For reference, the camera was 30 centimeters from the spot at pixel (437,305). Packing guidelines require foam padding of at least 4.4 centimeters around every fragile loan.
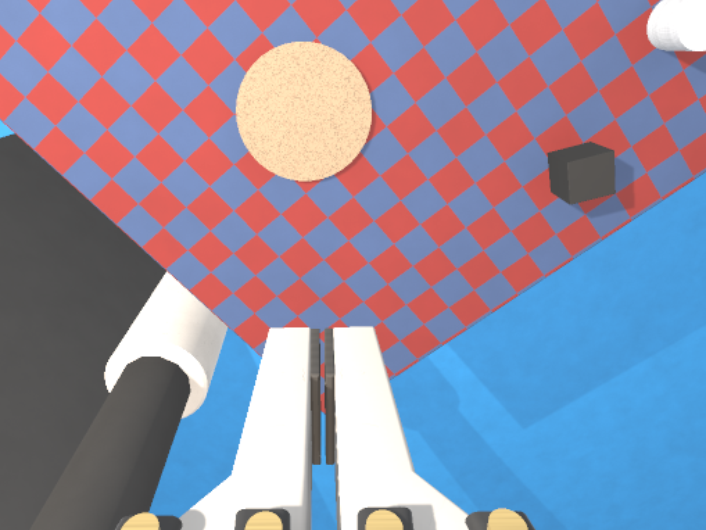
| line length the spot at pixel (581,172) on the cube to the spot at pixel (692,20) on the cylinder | 7.8 centimeters. |
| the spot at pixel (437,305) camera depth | 30 centimeters. |
